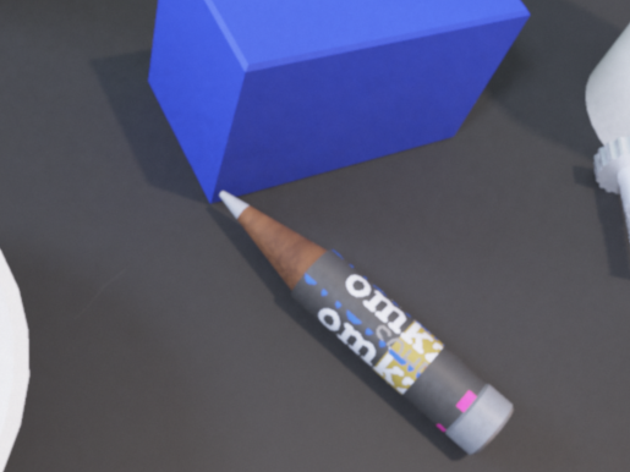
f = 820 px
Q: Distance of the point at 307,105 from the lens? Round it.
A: About 23 centimeters.
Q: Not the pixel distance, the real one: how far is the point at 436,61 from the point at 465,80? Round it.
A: Roughly 2 centimeters.
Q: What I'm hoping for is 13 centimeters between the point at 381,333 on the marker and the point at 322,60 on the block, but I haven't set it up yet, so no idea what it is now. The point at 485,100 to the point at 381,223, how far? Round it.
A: They're about 7 centimeters apart.
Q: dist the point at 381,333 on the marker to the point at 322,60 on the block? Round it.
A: I get 7 centimeters.
